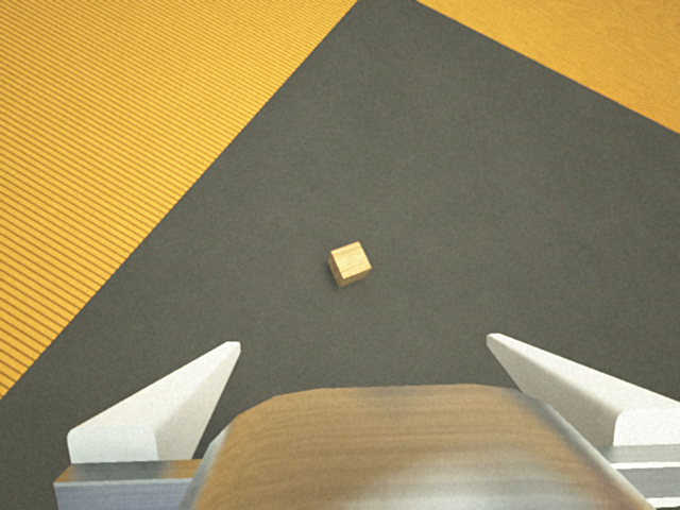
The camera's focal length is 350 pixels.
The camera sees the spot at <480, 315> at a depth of 348 millimetres.
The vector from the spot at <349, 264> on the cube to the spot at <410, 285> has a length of 74 millimetres.
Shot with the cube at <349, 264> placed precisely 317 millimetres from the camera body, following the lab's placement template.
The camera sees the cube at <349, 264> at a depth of 317 millimetres.
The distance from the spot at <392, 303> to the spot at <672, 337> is 305 millimetres.
